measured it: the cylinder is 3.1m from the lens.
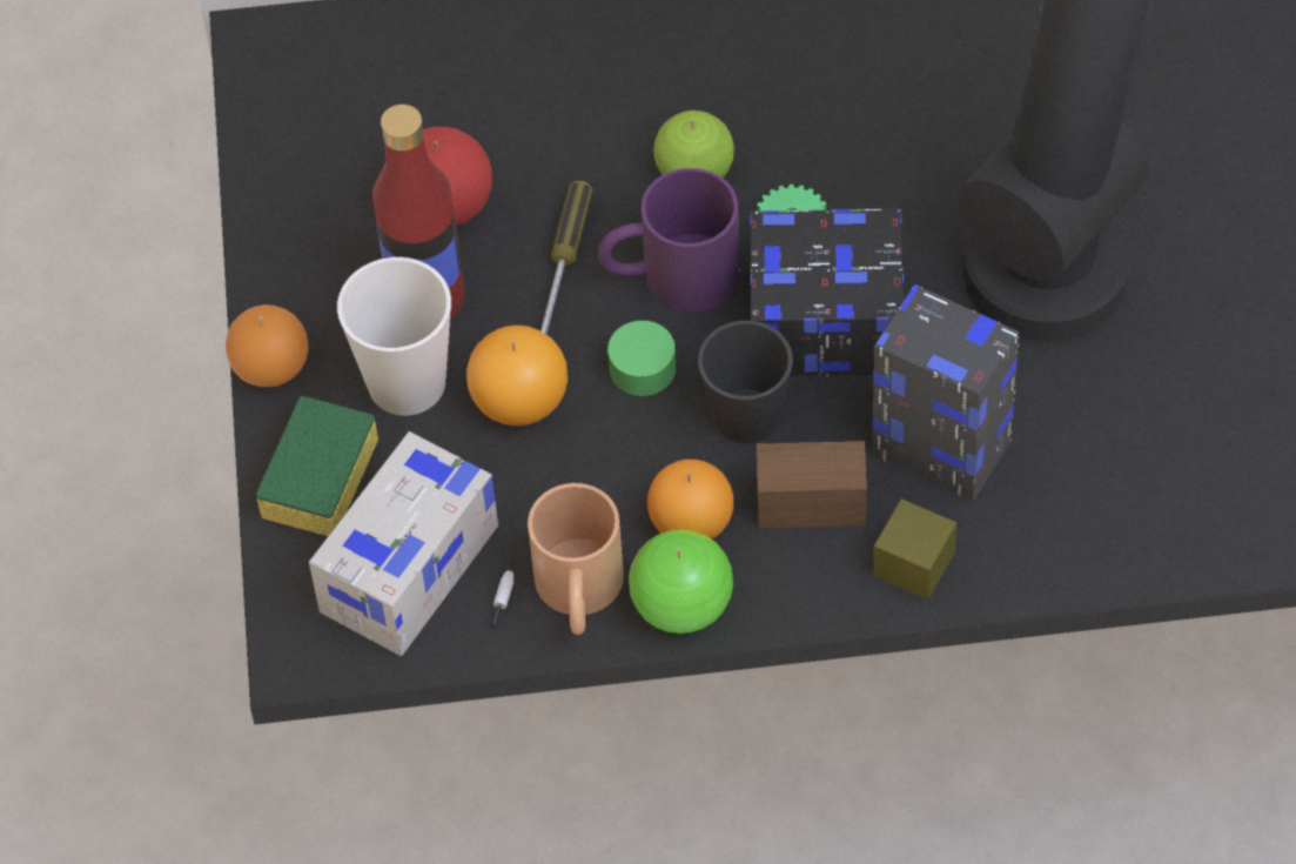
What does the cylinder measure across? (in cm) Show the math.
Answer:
Depth = 310.0 cm (your figure)
Opposite edges: (609, 358), (675, 358)
Apparent span = 675 - 609 = 66 px
Focal length ≈ 4010 px
Real span = depth × apparent span / focal length = 310.0 × 66 / 4010 = 5.1 cm
